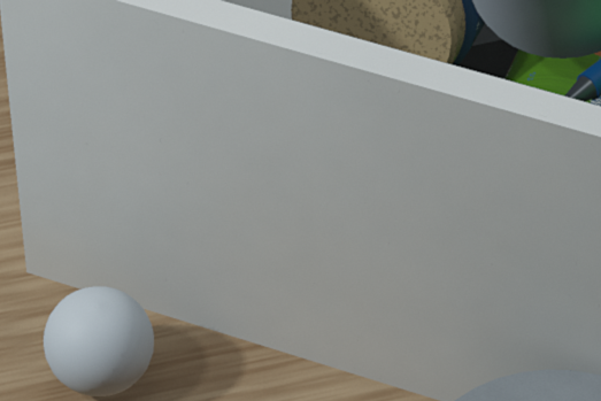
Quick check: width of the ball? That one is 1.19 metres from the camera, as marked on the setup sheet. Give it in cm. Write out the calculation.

Distance ≈ 119.0 cm (your figure)
Edges: (44, 341), (153, 341)
Size in the image = 153 − 44 = 109 px
Focal length ≈ 2630 px
Actual size = distance × size in the image / focal length = 119.0 × 109 / 2630 = 4.9 cm
